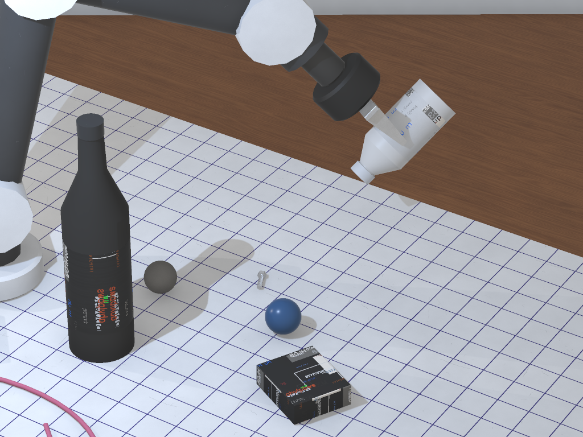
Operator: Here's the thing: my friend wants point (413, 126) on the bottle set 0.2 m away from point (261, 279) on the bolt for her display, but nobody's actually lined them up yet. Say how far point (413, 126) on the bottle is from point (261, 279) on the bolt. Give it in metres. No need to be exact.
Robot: It comes to 0.3 m.
